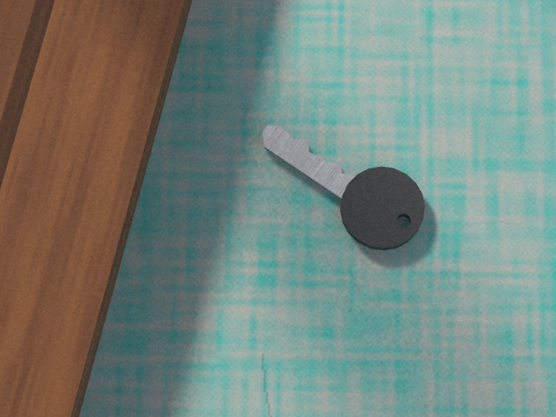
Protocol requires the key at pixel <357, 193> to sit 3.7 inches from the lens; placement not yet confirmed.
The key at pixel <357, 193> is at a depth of 23.8 inches.
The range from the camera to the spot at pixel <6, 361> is 22.7 inches.
